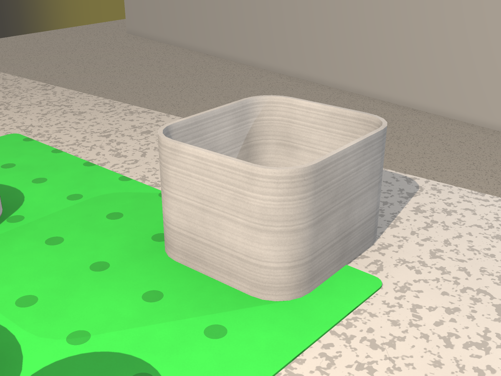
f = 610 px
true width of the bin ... 0.147 m
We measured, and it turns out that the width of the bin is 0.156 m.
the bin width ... 0.156 m
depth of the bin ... 0.358 m
